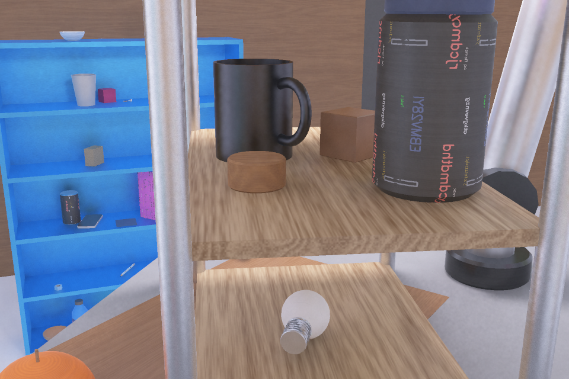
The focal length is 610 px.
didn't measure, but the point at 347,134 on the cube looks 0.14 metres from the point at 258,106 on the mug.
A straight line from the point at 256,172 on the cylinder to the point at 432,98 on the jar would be 0.14 metres long.
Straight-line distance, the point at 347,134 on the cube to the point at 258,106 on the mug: 0.09 metres.
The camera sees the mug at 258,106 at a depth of 0.55 metres.
